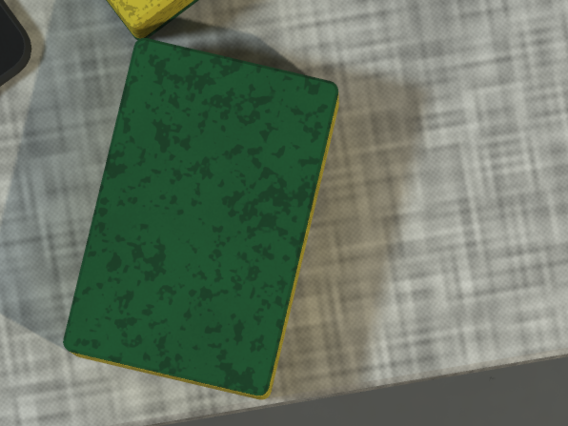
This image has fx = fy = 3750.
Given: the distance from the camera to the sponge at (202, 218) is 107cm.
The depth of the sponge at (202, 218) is 107cm.
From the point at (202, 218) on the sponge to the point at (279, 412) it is 84cm.
